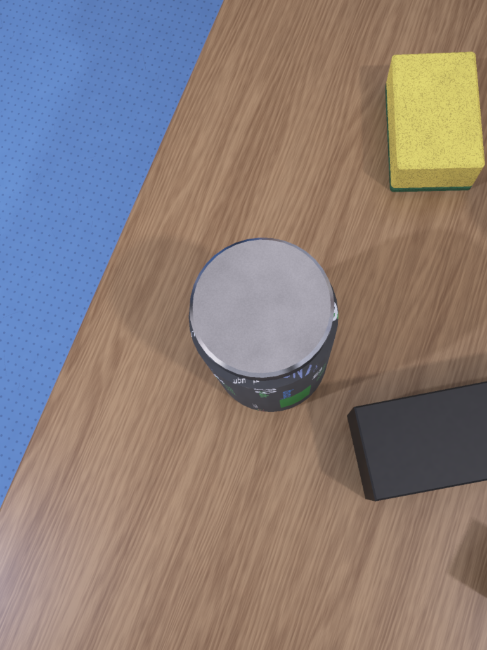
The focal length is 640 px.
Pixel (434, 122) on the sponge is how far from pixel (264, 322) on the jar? 23.3 cm
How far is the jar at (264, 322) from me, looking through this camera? 33.1 cm
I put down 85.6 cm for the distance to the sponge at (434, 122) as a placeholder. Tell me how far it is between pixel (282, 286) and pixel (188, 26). 142 cm
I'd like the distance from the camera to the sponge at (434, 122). 46.2 cm
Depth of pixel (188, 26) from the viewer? 155.8 cm
